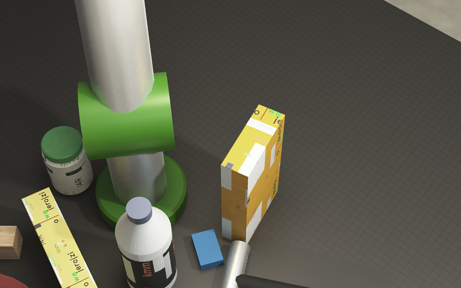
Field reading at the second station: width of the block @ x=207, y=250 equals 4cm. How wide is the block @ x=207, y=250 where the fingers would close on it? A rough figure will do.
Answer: 4cm.
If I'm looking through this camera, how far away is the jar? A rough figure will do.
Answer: Approximately 121cm.
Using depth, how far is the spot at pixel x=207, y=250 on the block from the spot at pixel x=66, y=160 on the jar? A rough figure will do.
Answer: Approximately 27cm.
